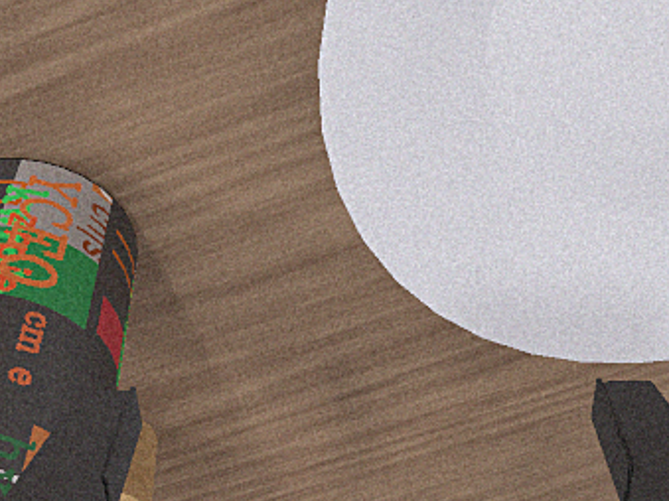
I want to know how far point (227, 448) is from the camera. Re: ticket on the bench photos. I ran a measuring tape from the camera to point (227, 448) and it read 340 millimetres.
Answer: 340 millimetres
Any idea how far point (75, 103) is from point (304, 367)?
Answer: About 129 millimetres
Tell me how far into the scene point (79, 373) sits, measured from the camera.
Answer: About 203 millimetres
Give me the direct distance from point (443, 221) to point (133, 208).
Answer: About 95 millimetres
